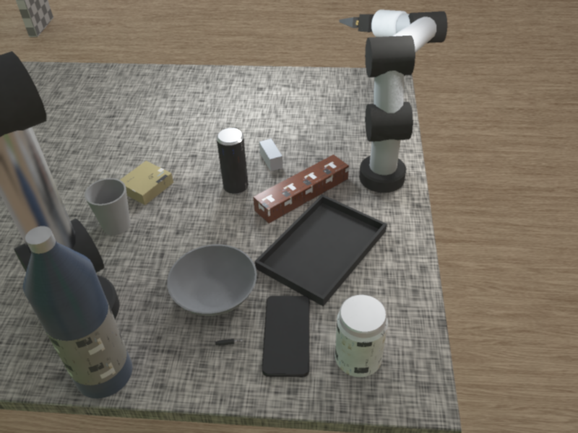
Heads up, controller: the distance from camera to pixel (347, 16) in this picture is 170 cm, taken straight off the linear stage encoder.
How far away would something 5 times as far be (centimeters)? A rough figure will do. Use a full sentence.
It works out to 850 cm.
